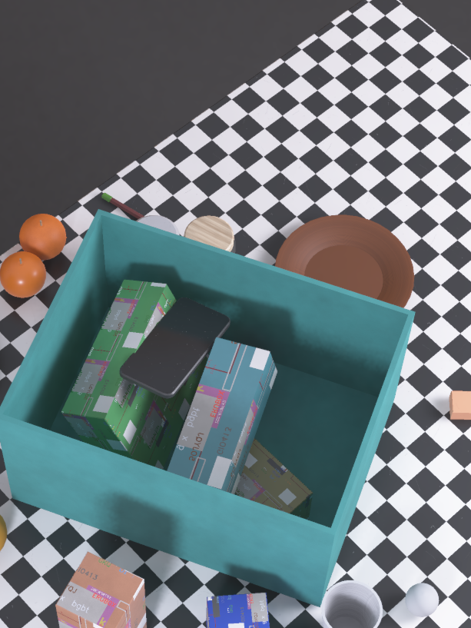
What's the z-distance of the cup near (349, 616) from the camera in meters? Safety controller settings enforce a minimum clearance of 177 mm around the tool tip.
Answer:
1.96 m.
